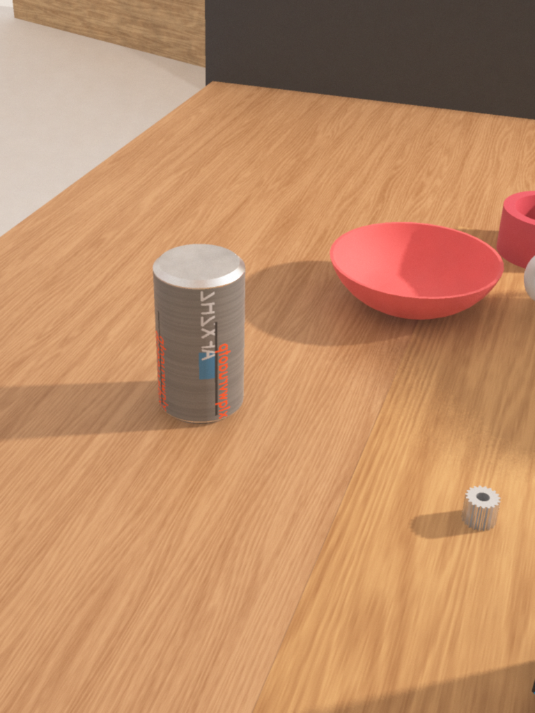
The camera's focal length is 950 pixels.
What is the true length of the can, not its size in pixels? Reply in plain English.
Roughly 134 mm.
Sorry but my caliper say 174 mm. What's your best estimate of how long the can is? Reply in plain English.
That's given as 174 mm.
